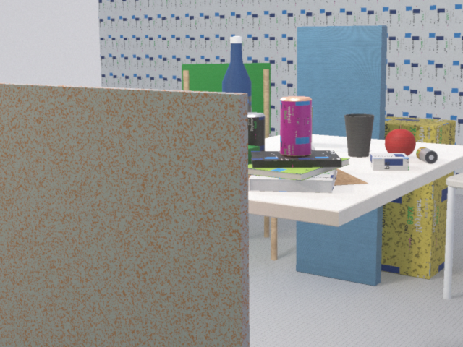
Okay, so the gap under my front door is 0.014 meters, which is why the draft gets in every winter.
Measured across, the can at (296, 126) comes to 0.06 meters.
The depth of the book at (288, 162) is 1.55 meters.
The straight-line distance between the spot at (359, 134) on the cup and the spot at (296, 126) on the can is 0.37 meters.
